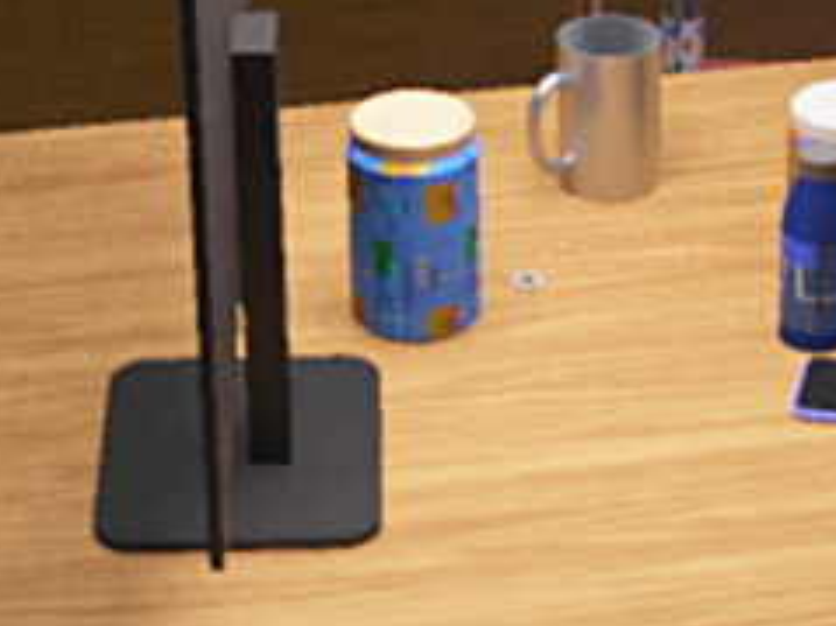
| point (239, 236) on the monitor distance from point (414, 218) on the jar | 0.2 m |
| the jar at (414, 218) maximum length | 0.16 m |
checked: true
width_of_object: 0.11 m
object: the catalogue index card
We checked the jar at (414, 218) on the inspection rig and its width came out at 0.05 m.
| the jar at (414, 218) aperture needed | 0.05 m |
